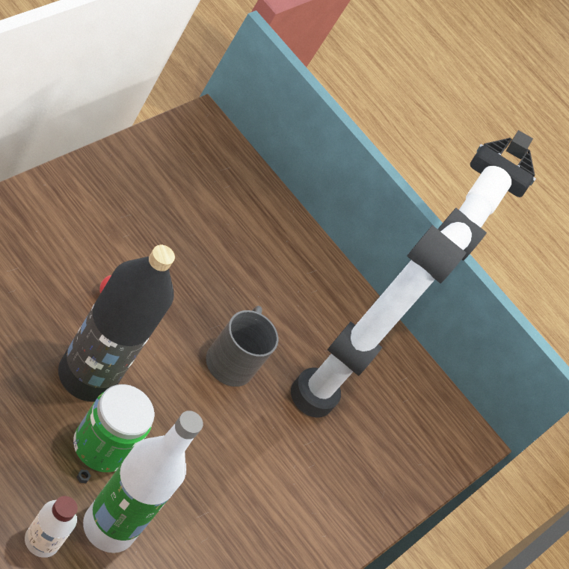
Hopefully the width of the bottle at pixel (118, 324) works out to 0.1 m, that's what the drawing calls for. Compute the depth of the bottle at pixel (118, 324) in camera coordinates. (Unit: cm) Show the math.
Real size ~ 8.6 cm
Endpoints: (94, 303), (147, 339)
Size in pixels = sqrt((147 - 94)**2 + (339 - 303)**2) = 64 px
Focal length ~ 1480 px
Depth = focal length * real size / size in pixels = 1480 * 8.6 / 64 = 198.9 cm
